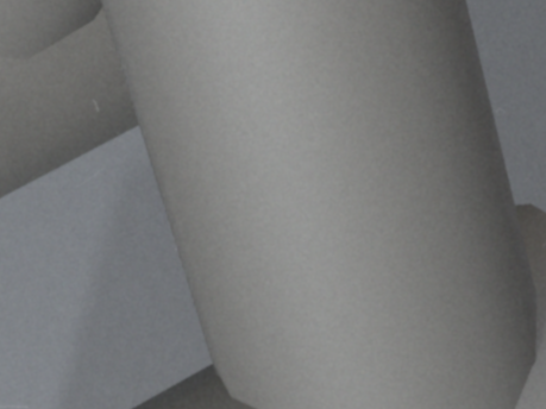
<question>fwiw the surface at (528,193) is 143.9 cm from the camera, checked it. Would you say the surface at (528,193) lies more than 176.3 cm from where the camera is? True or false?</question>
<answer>False</answer>
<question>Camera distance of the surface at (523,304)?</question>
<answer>The camera is 101.2 cm from the surface at (523,304).</answer>
